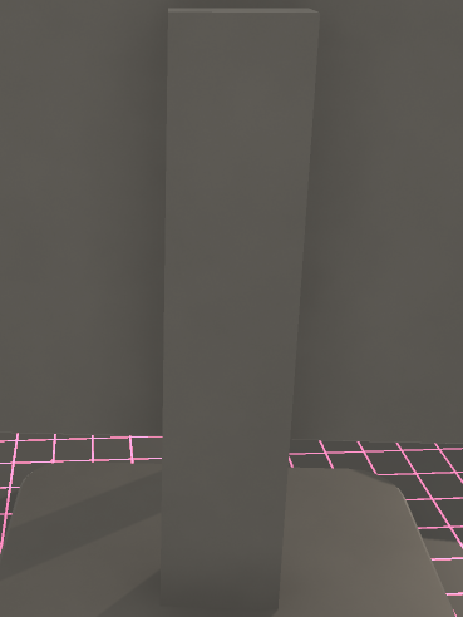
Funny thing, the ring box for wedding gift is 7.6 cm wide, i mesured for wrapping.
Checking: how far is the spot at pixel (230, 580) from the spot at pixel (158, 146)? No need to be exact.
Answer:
20 cm.
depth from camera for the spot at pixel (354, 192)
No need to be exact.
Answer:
35 cm.
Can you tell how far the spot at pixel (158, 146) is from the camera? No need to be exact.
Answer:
34 cm.
